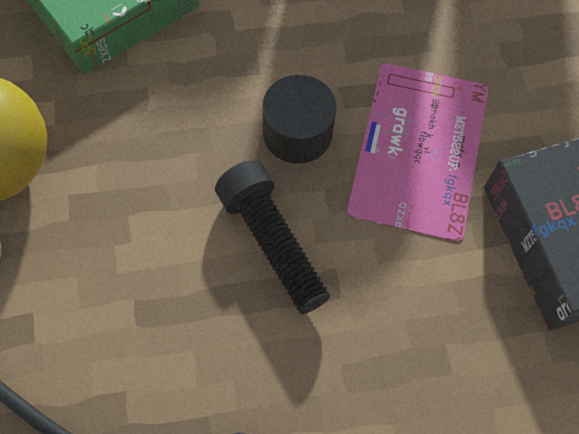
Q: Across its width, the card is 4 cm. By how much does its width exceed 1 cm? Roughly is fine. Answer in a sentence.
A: That would be 3 cm.
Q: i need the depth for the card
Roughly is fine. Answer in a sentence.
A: The z-distance from the camera to the card is 28 cm.
